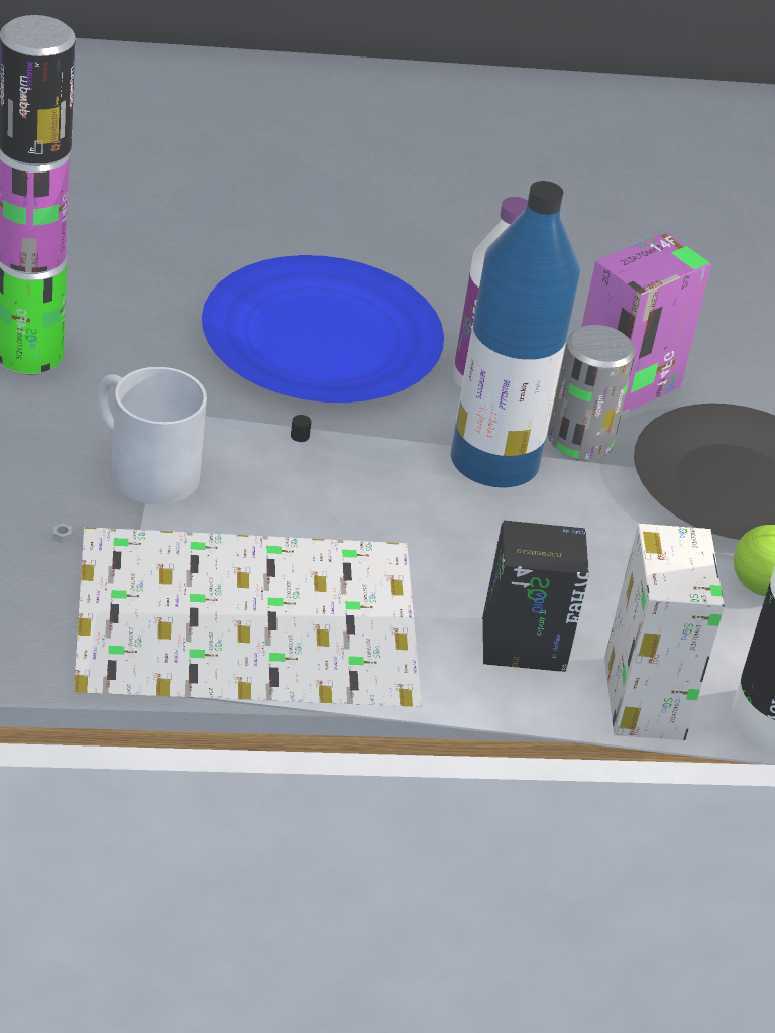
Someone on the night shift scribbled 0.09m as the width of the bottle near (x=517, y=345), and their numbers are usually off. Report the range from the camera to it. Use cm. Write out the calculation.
Real size: about 8.6 cm
Opposite edges: (473, 324), (565, 343)
Size in the image = sqrt((565 - 473)^2 + (343 - 324)^2) = 94 px
Focal length: about 2380 px
Depth = focal length * real size / size in the image = 2380 * 8.6 / 94 = 217.7 cm
